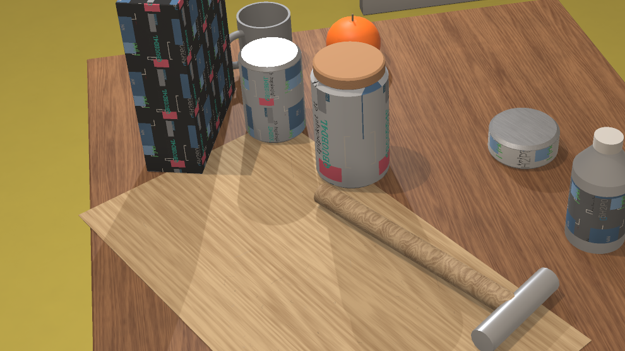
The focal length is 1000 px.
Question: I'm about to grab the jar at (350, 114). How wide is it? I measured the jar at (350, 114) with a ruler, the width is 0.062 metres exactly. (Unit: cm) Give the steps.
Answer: Real span ~ 6.2 cm (given)
No estimate is needed, so the answer is 6.2 cm.
